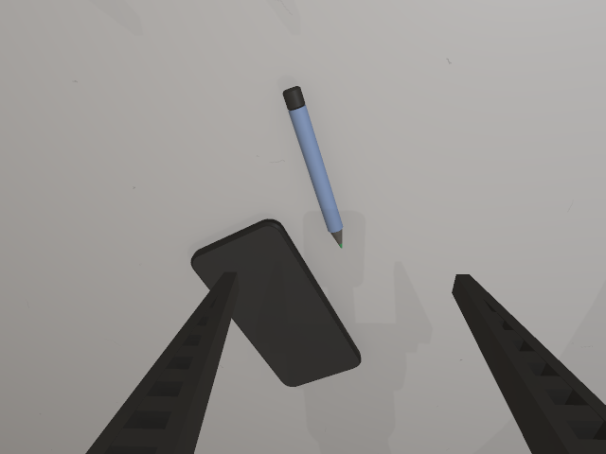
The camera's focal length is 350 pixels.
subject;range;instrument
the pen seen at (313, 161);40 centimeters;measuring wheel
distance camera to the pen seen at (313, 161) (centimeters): 40
